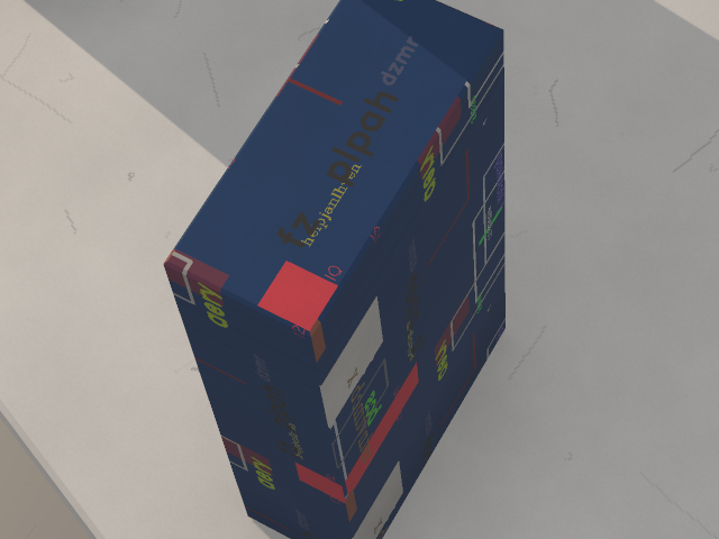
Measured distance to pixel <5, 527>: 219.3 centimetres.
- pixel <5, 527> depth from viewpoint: 219.3 centimetres
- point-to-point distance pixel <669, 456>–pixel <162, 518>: 20.7 centimetres
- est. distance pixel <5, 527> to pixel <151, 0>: 133.9 centimetres
